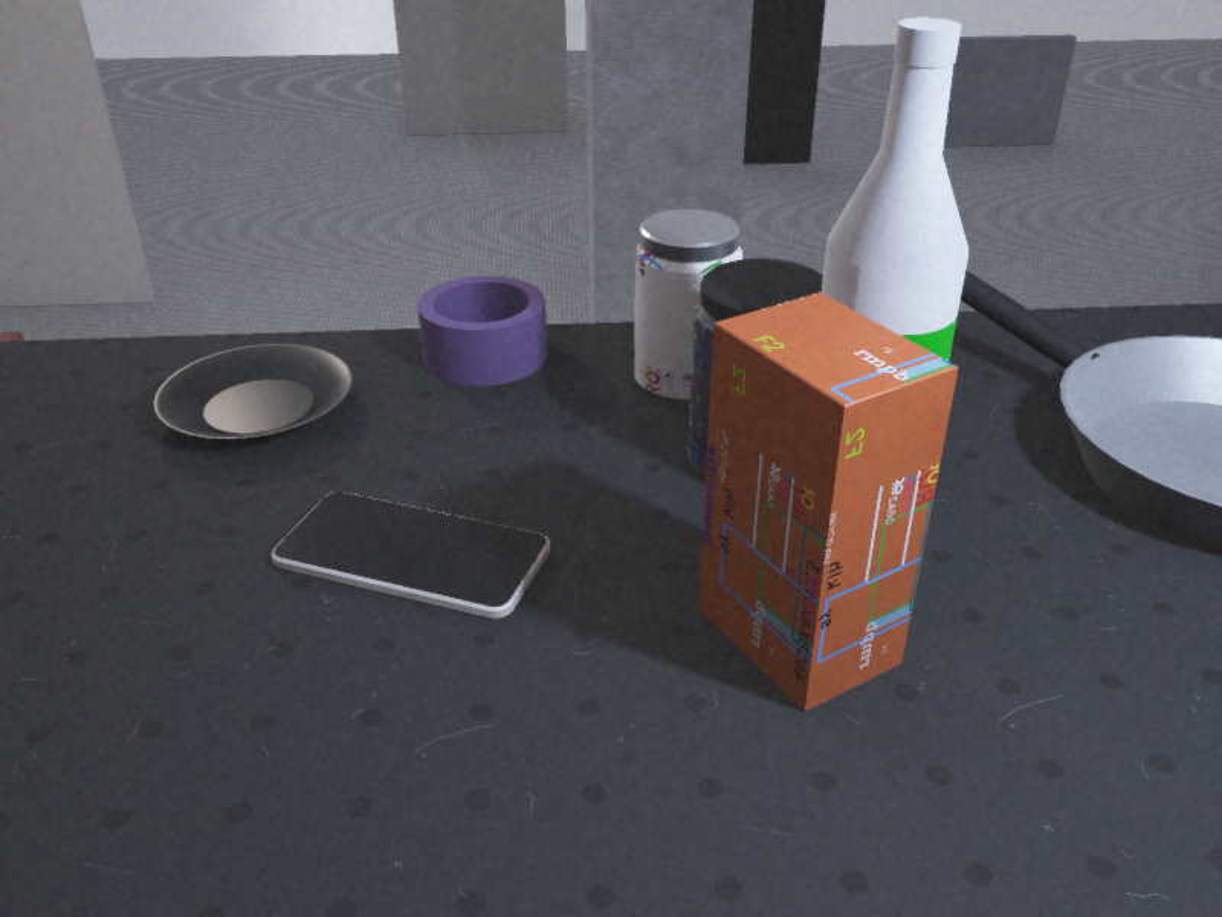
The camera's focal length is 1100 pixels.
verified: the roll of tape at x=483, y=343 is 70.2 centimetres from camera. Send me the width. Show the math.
Distance = 70.2 cm, as given
Opposite edges: (420, 334), (545, 327)
Apparent size = √((545 - 420)² + (334 - 327)²) = 125 px
True size = distance · apparent size / focal length = 70.2 · 125 / 1100 = 8.0 cm
